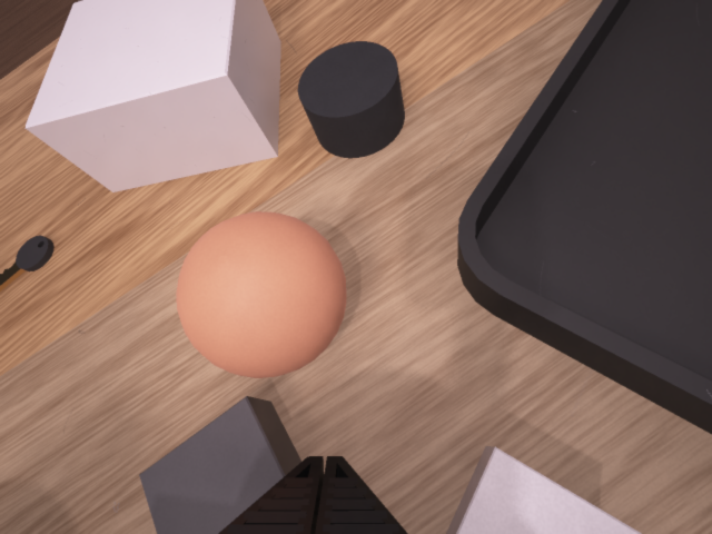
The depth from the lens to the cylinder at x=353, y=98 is 6.6 in.
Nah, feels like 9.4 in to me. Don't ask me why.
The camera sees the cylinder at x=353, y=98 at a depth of 6.6 in.
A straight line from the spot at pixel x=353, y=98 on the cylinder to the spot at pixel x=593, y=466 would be 6.3 in long.
